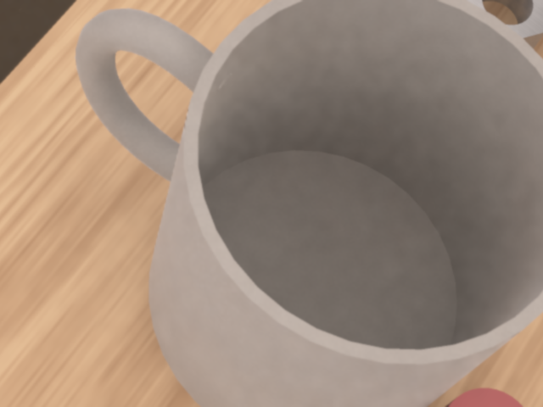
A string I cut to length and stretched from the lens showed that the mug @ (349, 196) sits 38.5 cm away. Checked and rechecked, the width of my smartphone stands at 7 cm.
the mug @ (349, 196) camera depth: 38.5 cm
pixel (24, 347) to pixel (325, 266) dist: 8.9 cm
